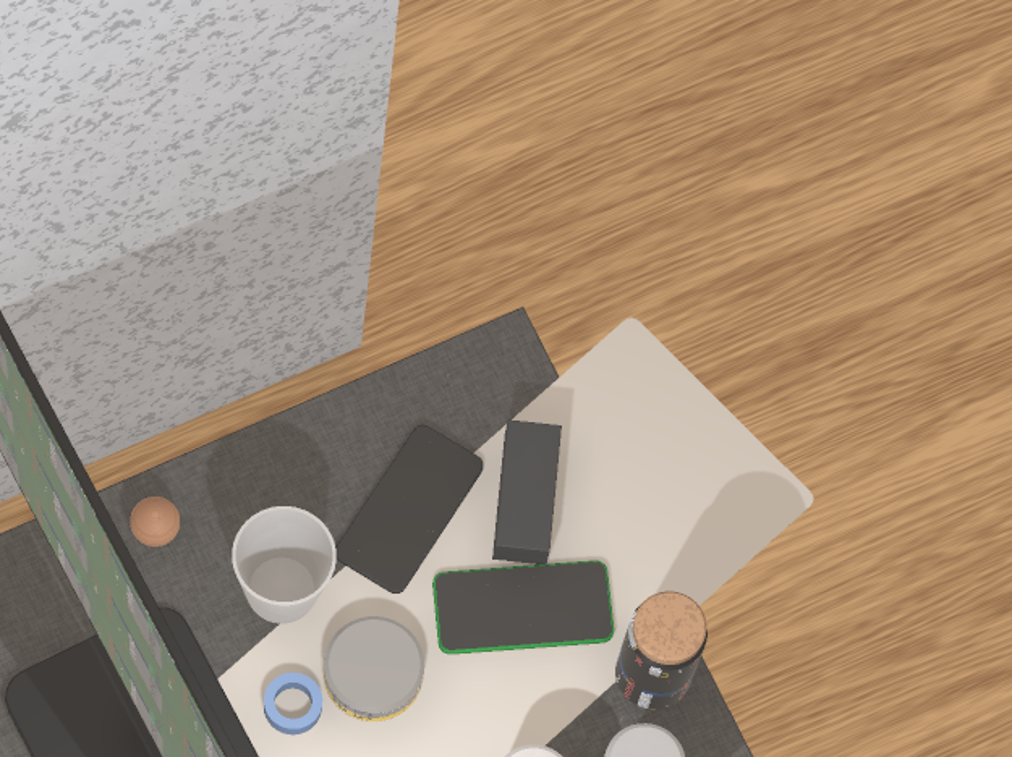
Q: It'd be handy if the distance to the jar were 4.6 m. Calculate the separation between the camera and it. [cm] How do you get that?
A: Real size ≈ 6.2 cm
Edge pixels: (626, 638), (698, 662)
Apparent size = √((698 − 626)² + (662 − 638)²) = 76 px
Focal length ≈ 4580 px
Depth = focal length × real size ÷ apparent size = 4580 × 6.2 ÷ 76 = 373.6 cm
